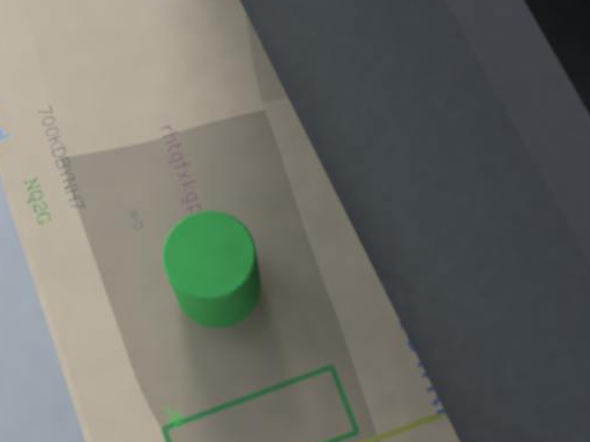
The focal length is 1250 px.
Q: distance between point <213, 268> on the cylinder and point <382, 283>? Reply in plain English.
Point <213, 268> on the cylinder and point <382, 283> are 2.1 in apart.

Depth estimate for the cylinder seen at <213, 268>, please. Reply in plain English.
The distance between the lens and the cylinder seen at <213, 268> is 12.7 in.

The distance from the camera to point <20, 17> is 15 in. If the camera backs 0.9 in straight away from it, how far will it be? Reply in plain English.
Going by the figure you gave, it's 15.9 in.

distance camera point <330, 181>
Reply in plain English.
In camera coordinates, point <330, 181> has a depth of 14.3 in.

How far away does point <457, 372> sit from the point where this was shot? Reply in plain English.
The distance from the camera to point <457, 372> is 11.9 in.

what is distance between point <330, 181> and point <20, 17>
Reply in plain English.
The vector from point <330, 181> to point <20, 17> has a length of 4.3 in.

